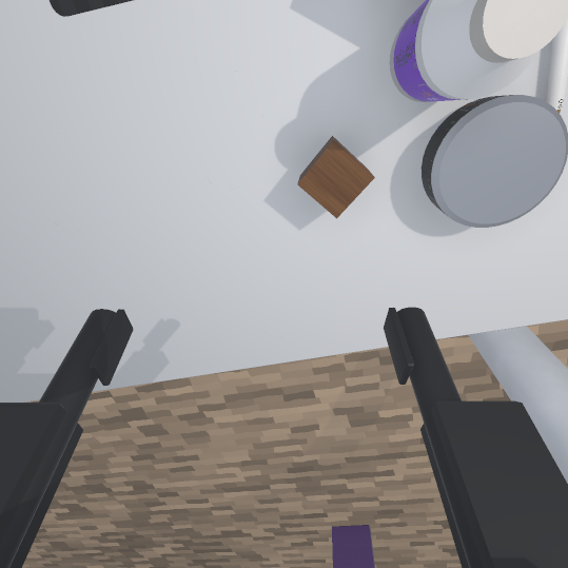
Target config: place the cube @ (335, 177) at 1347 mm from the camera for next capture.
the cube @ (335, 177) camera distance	234 mm.
